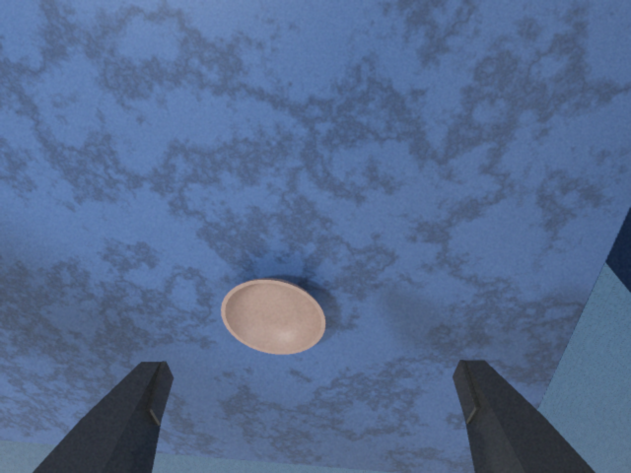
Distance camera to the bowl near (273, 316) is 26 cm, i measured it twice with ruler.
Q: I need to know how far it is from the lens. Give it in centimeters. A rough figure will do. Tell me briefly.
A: 26 cm, as you mentioned.
